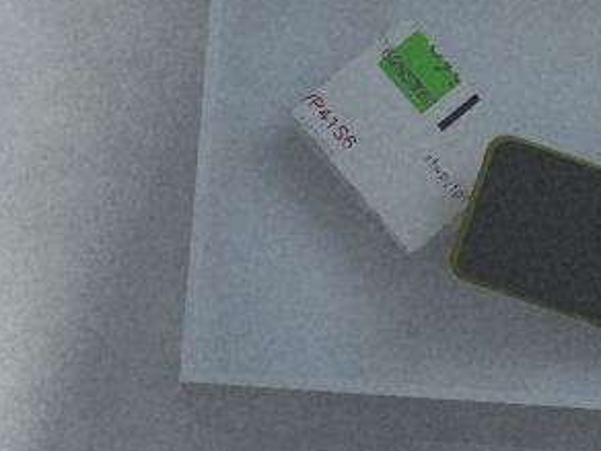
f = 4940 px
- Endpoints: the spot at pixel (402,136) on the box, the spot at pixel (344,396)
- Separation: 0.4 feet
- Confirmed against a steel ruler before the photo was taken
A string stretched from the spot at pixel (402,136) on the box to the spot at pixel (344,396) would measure 0.4 feet.
